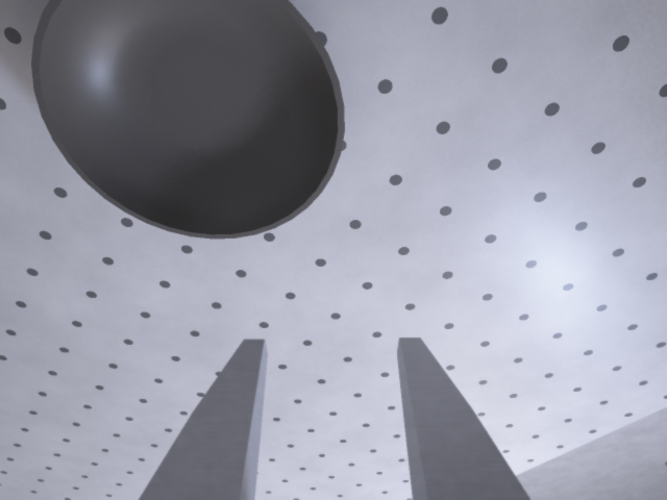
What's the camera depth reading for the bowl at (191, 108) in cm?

About 22.3 cm.

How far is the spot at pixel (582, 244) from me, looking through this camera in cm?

The camera is 28.6 cm from the spot at pixel (582, 244).

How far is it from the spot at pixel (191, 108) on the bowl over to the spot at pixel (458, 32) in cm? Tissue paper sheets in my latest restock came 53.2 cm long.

It's about 12.9 cm.

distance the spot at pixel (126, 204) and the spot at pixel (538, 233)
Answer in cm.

Just about 23.5 cm.

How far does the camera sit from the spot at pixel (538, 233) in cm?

I'd estimate 28 cm.

